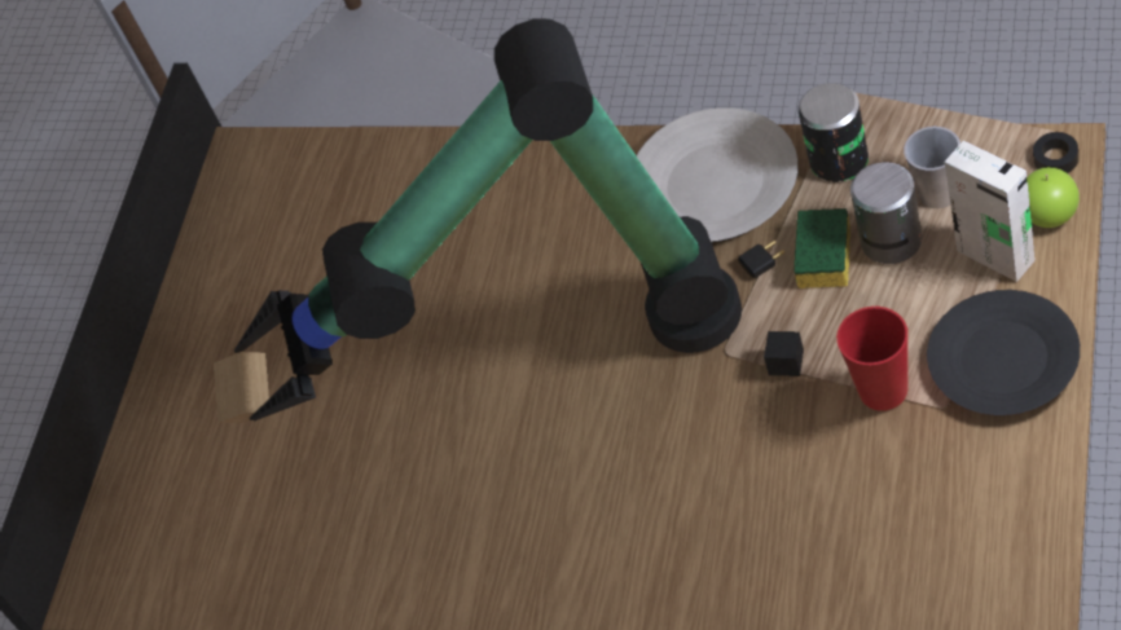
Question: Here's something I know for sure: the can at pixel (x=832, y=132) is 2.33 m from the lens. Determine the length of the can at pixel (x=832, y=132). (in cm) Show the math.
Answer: Distance = 233.0 cm, as given
Opposite edges: (824, 84), (843, 181)
Span in the image = sqrt((843 - 824)^2 + (181 - 84)^2) = 99 px
Focal length ≈ 2210 px
Real span = distance * span in the image / focal length = 233.0 * 99 / 2210 = 10.4 cm
